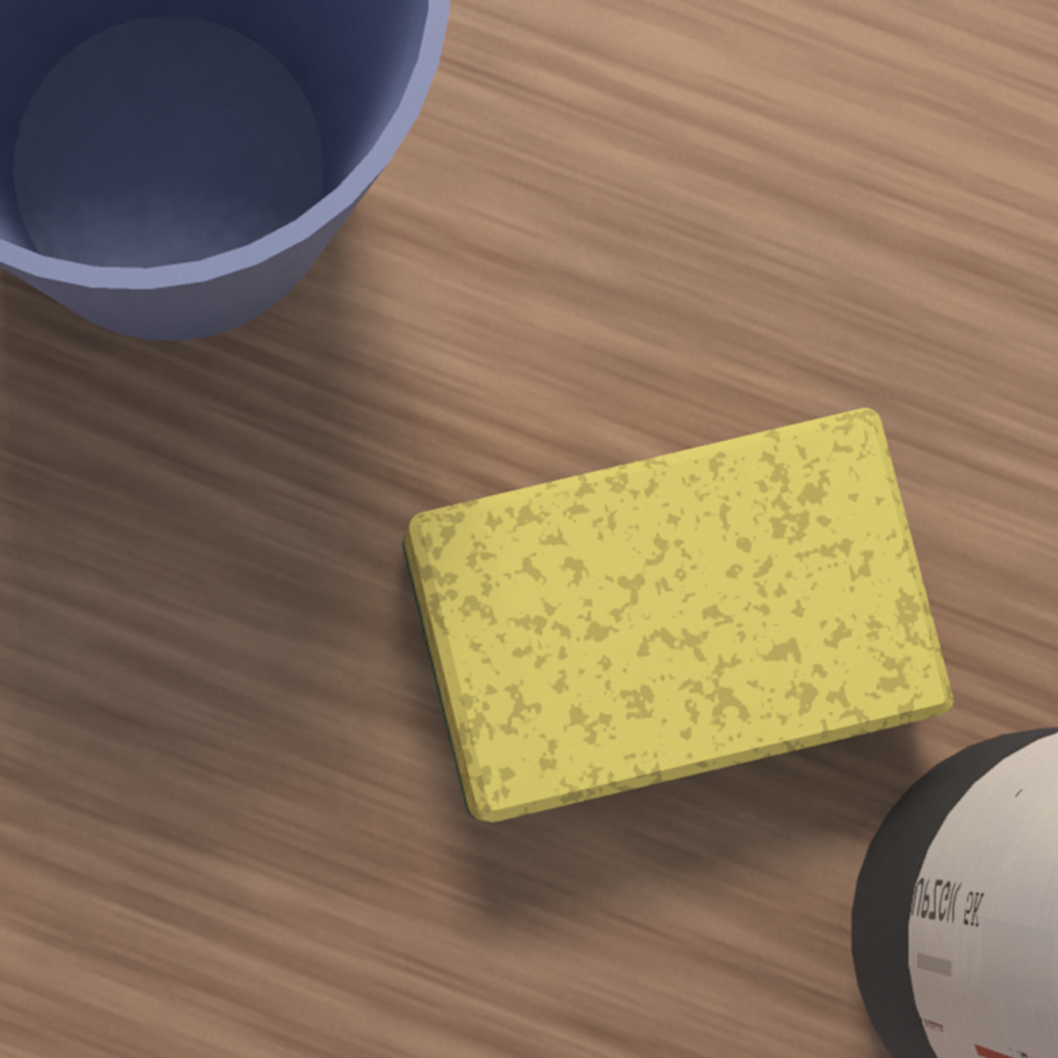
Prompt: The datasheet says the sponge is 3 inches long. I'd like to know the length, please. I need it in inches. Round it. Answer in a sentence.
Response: It's 3 inches long.

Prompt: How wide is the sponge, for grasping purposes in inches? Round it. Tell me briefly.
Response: 2 inches

